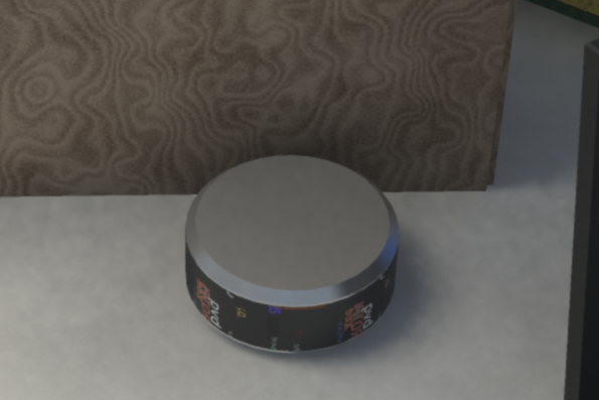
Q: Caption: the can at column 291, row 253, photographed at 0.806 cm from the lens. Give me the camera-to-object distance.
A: About 0.806 metres, going by the photo. Is 0.806 cm a typo?
